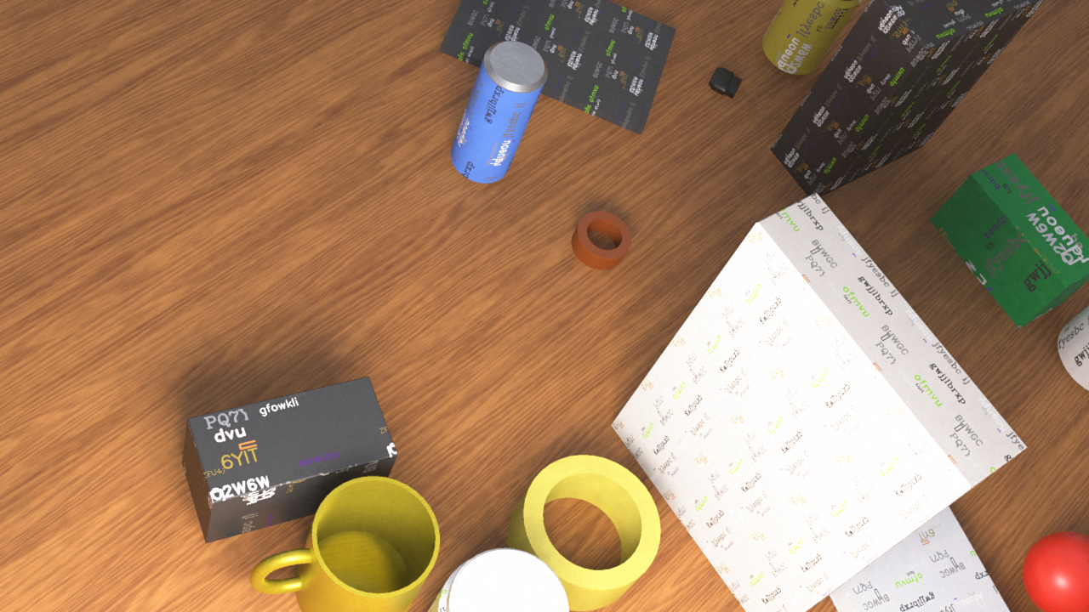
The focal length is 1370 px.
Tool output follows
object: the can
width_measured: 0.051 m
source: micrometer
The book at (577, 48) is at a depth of 1.28 m.
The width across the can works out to 0.051 m.
